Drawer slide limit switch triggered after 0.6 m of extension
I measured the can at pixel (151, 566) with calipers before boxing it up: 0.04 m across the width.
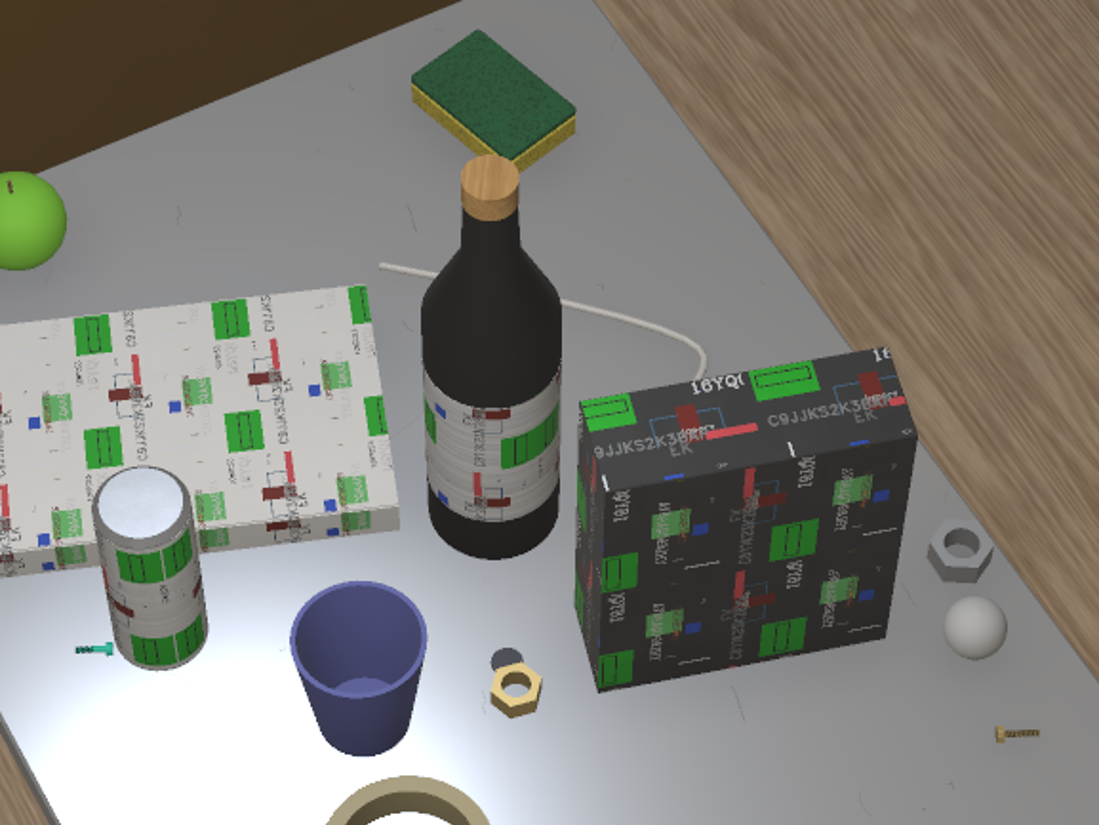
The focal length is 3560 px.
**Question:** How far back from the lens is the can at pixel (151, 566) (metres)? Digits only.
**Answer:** 1.49

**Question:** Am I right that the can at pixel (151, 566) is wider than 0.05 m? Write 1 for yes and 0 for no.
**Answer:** 0

